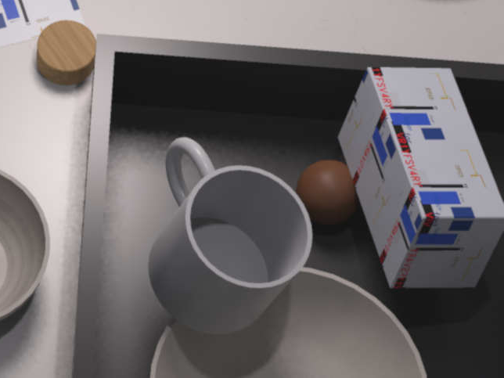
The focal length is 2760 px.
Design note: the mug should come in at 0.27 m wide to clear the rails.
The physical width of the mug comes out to 0.09 m.
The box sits 1.72 m from the camera.
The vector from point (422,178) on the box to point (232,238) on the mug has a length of 0.13 m.
